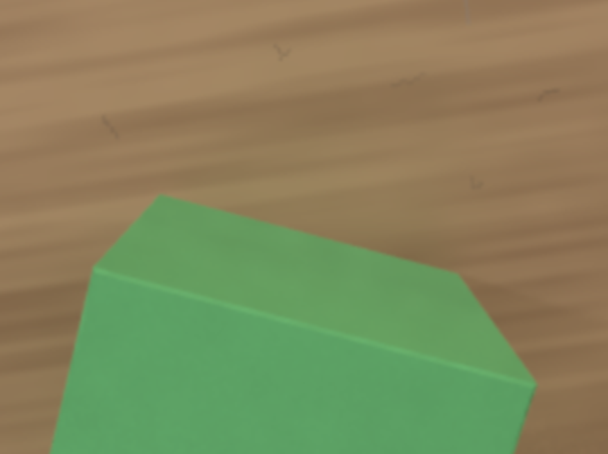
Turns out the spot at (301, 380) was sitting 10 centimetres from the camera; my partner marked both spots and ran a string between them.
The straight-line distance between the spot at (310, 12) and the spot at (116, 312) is 6.1 centimetres.
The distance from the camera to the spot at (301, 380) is 10 centimetres.
